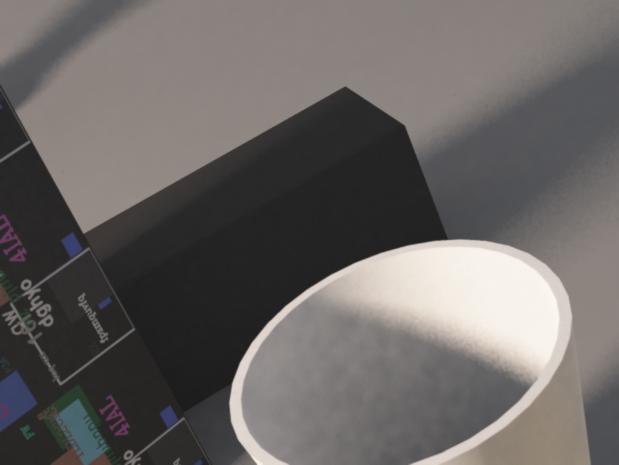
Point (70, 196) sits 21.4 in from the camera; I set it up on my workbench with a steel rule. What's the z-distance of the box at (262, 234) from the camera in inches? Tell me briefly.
15 in from the camera.
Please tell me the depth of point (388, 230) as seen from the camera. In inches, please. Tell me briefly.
15.7 in.
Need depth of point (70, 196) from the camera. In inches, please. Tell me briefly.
It's 21.4 in, as stated.
